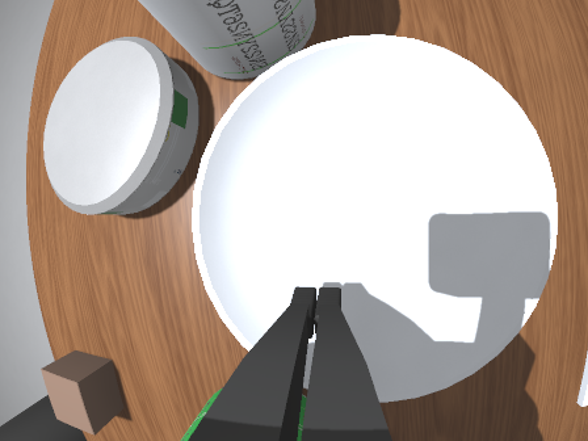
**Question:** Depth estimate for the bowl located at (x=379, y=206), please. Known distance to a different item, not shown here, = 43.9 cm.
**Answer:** 13.8 cm

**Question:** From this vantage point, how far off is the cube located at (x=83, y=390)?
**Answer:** 13.6 cm

